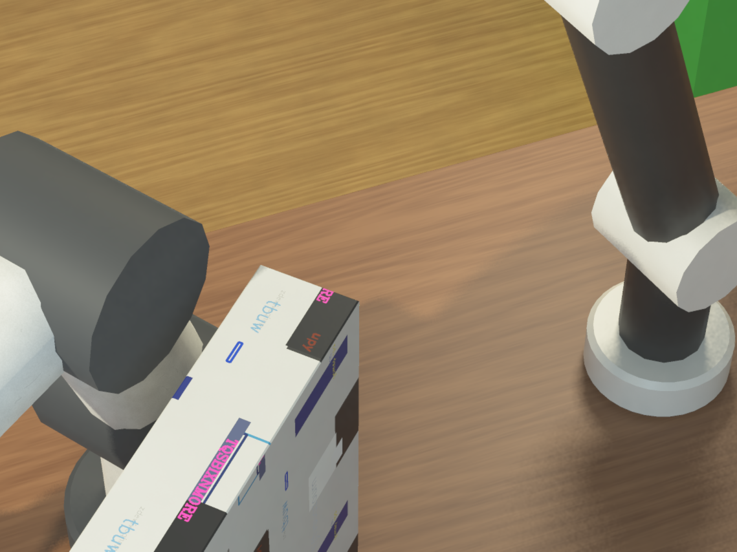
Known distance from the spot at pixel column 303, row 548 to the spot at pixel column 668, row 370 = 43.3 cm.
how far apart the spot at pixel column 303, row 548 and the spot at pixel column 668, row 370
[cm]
43.3 cm.
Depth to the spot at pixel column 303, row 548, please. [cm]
148.7 cm.
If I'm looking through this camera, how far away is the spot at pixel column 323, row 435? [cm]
143.9 cm.
